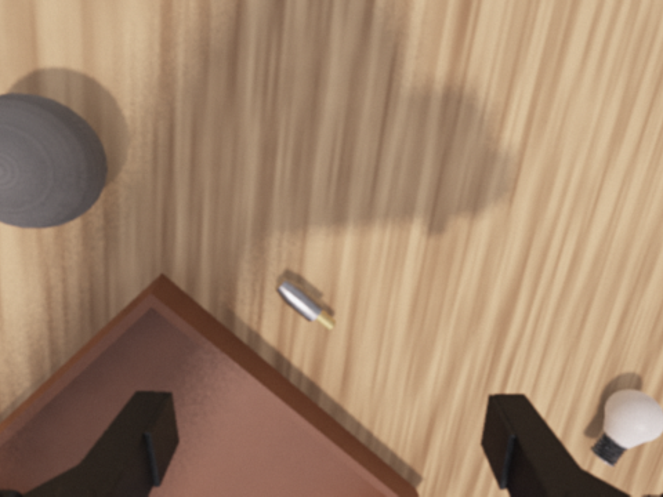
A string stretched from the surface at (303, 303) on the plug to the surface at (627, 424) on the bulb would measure 19 centimetres.
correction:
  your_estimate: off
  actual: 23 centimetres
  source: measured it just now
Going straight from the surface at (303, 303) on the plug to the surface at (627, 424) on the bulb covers 23 centimetres.
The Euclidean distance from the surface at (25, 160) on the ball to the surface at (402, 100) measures 16 centimetres.
